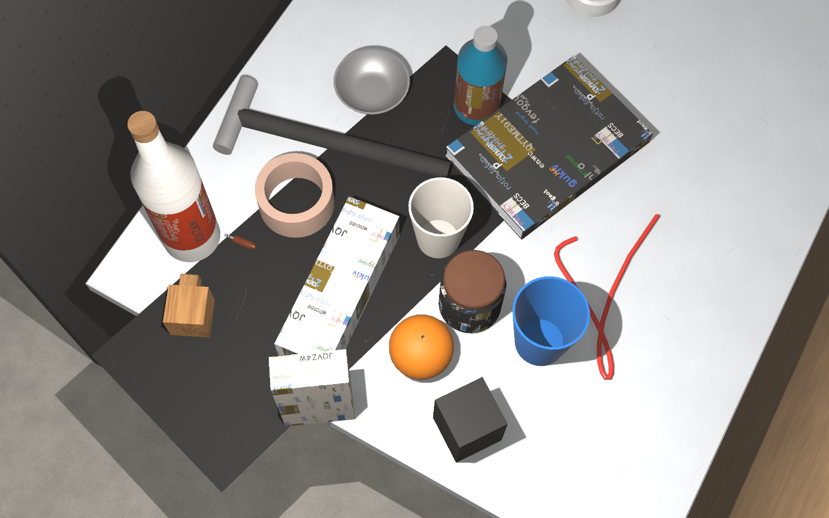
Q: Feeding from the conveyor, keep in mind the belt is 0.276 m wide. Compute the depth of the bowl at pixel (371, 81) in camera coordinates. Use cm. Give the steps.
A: Actual size ≈ 10.5 cm
Edge pixels: (333, 81), (409, 81)
Size in the image = 409 − 333 = 76 px
Focal length ≈ 1090 px
Depth = focal length × actual size ÷ size in the image = 1090 × 10.5 ÷ 76 = 150.6 cm
